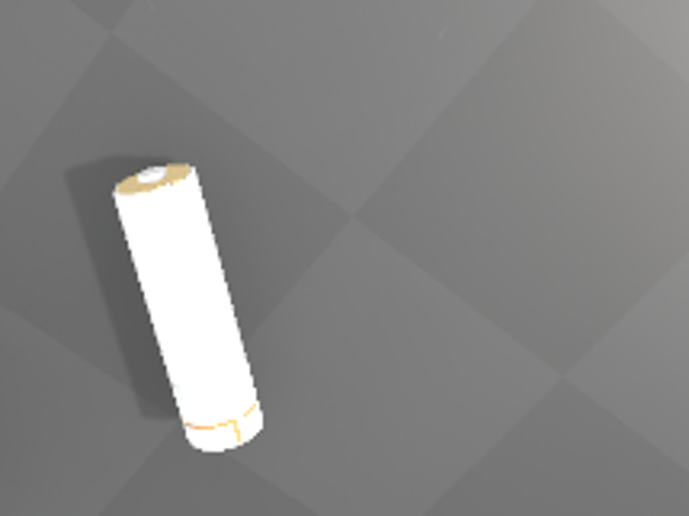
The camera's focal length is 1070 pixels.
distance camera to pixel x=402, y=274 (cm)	19.7
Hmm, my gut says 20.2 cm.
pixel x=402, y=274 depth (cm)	19.7
